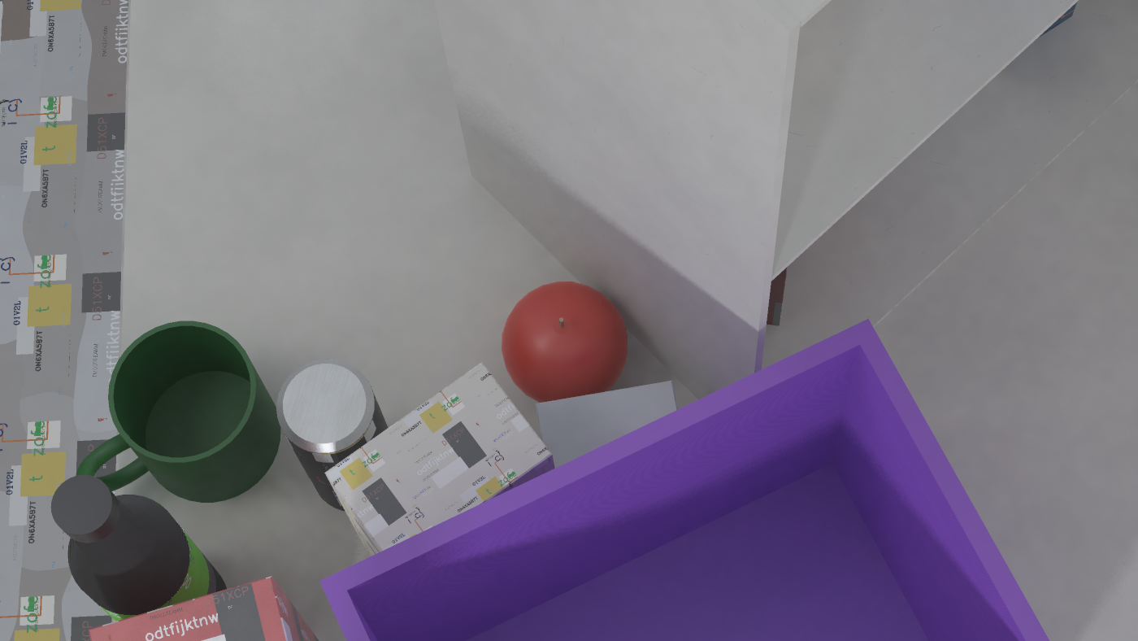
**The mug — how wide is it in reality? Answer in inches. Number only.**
4.3

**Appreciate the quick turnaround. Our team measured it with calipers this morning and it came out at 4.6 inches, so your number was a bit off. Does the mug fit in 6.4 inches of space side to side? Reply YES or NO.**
YES.

